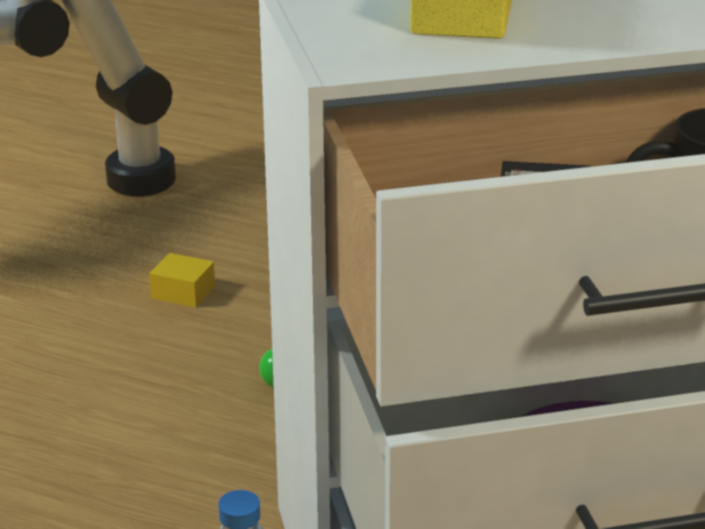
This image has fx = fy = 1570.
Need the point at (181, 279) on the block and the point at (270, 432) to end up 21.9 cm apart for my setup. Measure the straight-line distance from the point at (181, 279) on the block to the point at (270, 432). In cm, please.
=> 26.7
